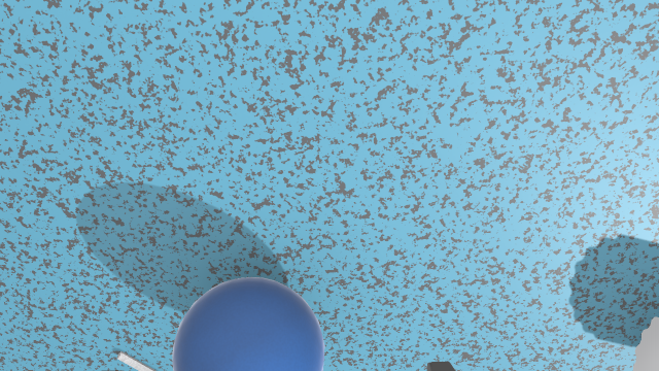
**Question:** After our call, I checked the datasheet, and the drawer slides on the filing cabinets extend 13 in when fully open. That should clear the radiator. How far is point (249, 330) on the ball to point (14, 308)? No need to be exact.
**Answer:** approx. 5 in

